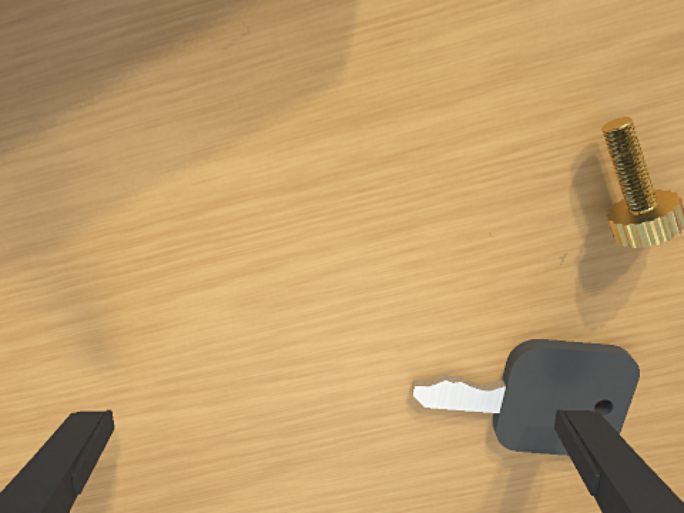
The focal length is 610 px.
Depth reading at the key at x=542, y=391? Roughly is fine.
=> ~13cm.
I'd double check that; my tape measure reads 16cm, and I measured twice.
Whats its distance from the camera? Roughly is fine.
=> 16cm.
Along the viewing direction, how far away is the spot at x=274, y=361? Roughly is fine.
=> ~16cm.
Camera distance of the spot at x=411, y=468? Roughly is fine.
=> ~17cm.
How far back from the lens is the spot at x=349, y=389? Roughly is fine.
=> ~16cm.
